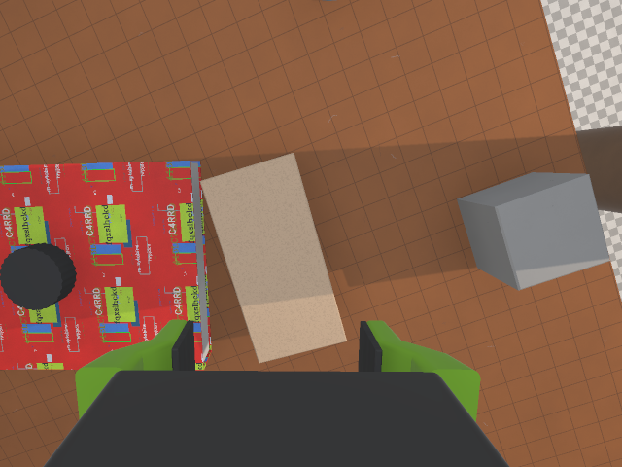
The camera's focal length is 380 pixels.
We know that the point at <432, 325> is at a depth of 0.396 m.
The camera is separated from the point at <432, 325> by 0.396 m.
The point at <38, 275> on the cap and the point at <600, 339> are 0.529 m apart.
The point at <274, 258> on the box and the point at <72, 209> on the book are 0.186 m apart.
